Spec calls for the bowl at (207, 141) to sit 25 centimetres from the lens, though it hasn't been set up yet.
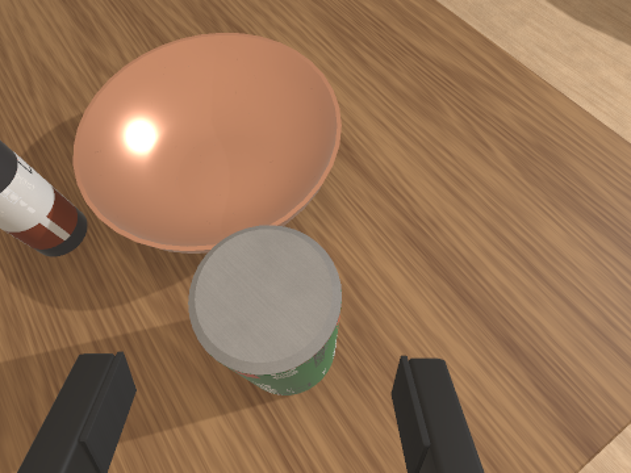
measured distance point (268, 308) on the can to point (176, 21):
37.9 centimetres
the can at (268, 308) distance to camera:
17 centimetres
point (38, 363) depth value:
28 centimetres
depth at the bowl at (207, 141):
35.3 centimetres
